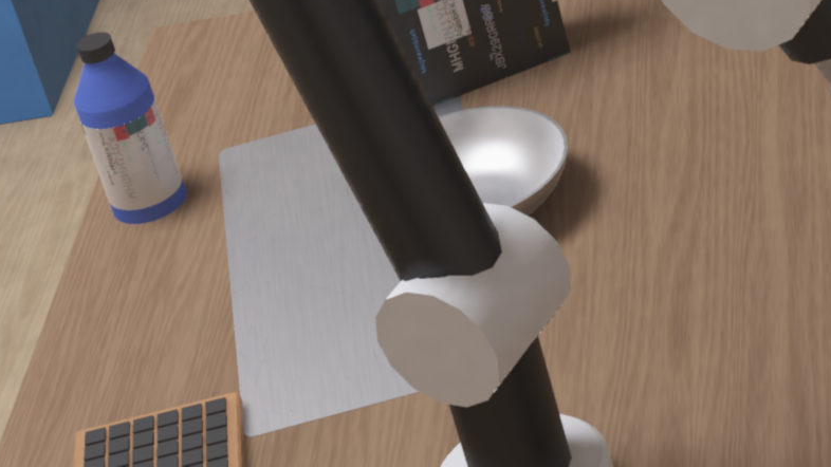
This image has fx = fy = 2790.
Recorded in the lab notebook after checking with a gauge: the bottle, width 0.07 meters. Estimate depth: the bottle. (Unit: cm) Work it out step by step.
Actual size = 7.0 cm (as stated)
Edge pixels: (86, 140), (160, 114)
Size in the image = sqrt((160 - 86)^2 + (140 - 114)^2) = 78 px
Distance from the camera = focal length * actual size / size in the image = 2790 * 7.0 / 78 = 250.4 cm
